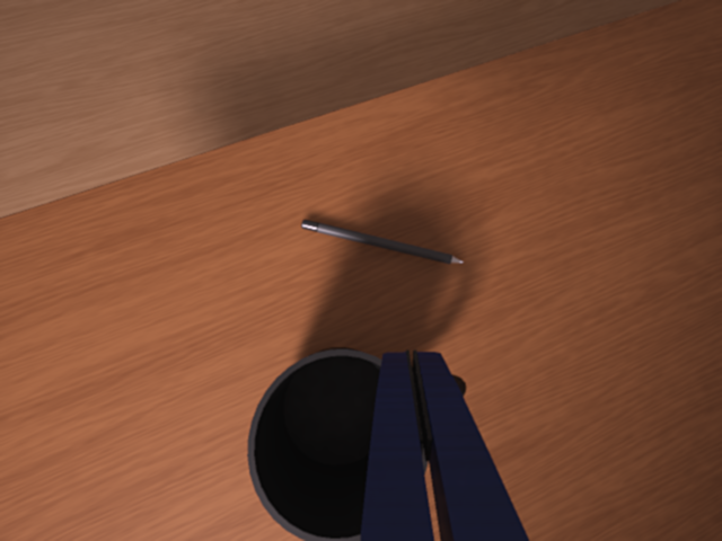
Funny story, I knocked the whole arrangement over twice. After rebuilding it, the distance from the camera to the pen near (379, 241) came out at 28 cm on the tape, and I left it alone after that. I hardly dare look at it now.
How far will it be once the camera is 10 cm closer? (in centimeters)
18 cm
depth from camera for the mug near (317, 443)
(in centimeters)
24.9 cm
